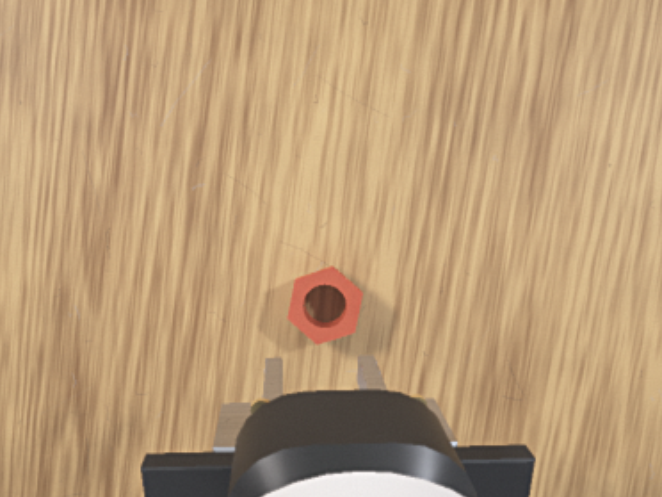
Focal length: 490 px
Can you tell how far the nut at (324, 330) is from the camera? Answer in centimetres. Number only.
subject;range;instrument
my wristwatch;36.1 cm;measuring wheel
27
